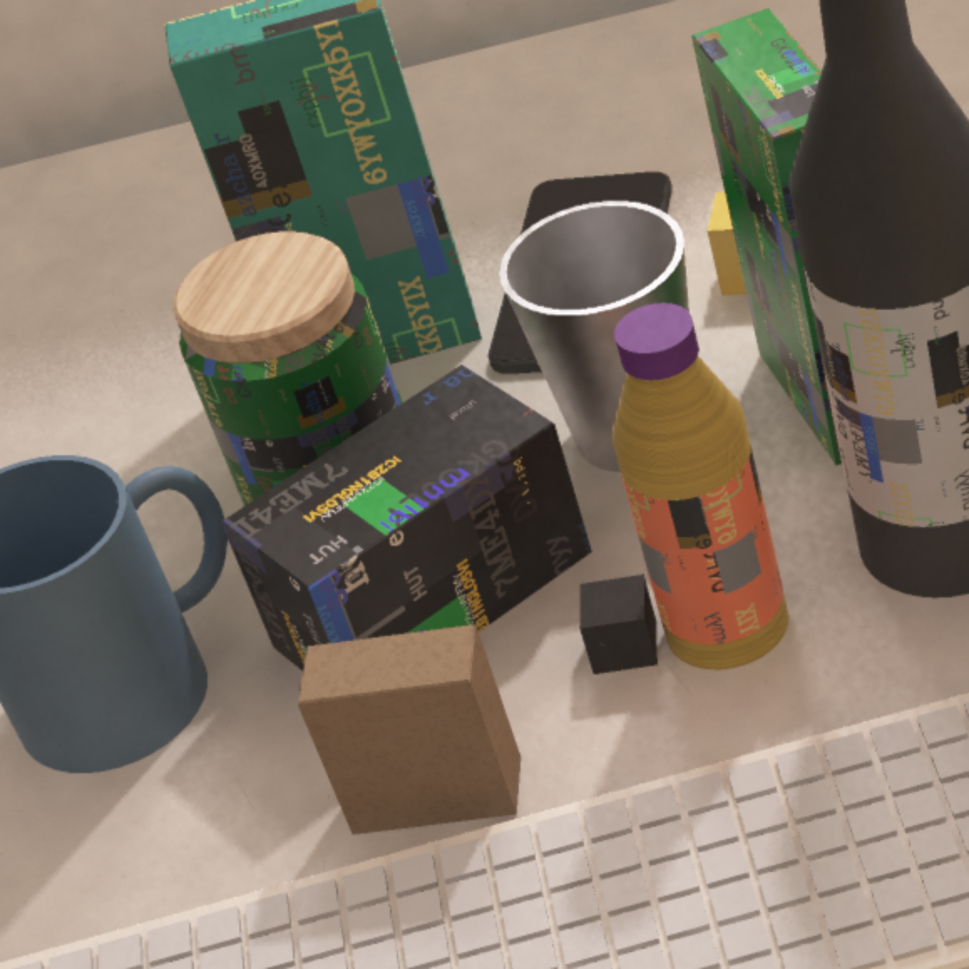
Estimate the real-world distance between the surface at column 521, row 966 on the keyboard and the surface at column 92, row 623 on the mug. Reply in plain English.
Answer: Just about 23.4cm.
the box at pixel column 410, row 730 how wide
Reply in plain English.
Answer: Maybe 7.3cm.
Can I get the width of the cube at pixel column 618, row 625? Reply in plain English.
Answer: Roughly 3.1cm.
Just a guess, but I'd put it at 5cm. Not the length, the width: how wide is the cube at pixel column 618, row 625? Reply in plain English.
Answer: Roughly 3.1cm.
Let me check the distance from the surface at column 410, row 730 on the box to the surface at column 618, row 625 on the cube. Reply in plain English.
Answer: roughly 10.7cm
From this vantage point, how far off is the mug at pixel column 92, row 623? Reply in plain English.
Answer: Looks like 102.8cm.
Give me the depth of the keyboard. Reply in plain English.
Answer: Close to 94.5cm.
